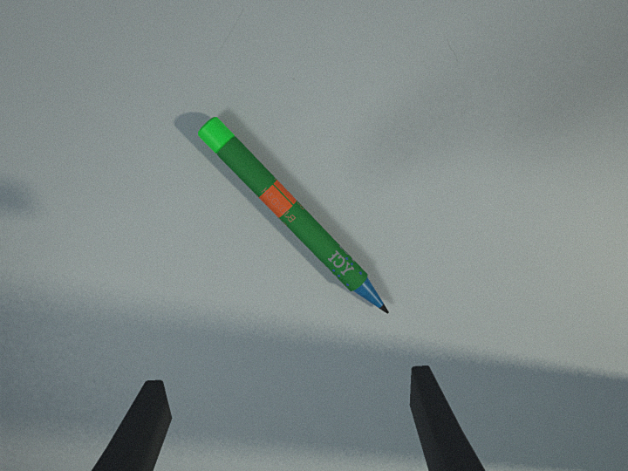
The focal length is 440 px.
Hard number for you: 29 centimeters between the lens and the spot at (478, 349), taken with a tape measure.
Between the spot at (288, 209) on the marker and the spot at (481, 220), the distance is 12 centimeters.
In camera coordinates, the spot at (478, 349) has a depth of 29 centimeters.
